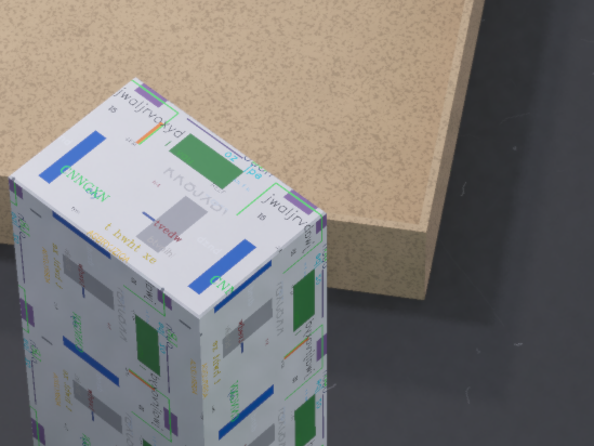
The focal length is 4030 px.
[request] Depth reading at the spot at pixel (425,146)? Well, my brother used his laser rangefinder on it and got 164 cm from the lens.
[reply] 164 cm
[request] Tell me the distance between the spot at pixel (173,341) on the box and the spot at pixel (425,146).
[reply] 28 cm
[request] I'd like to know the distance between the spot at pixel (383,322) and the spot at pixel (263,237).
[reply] 22 cm
